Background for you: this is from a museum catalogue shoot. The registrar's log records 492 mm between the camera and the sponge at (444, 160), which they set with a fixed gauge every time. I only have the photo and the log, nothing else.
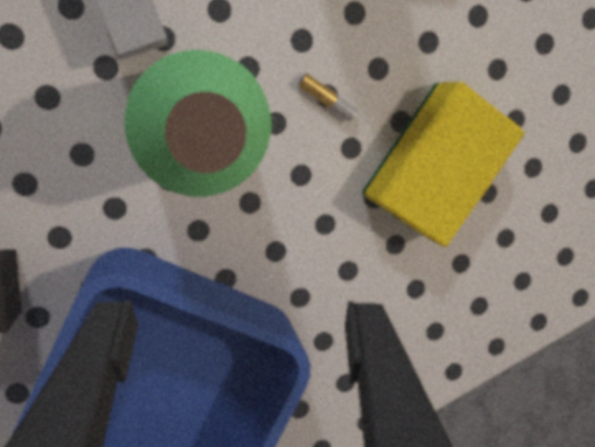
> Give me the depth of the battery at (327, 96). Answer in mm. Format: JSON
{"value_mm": 488}
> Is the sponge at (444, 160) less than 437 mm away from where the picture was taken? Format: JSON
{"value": false}
